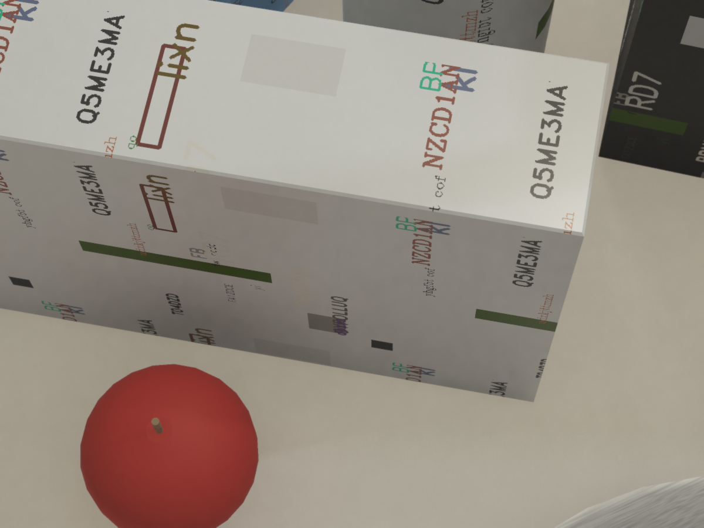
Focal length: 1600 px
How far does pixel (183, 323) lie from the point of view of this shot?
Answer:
I'd say 57 cm.
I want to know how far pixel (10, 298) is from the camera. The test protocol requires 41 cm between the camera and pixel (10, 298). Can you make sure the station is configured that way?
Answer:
Roughly 58.2 cm from the viewpoint.
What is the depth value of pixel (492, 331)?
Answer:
51.7 cm.
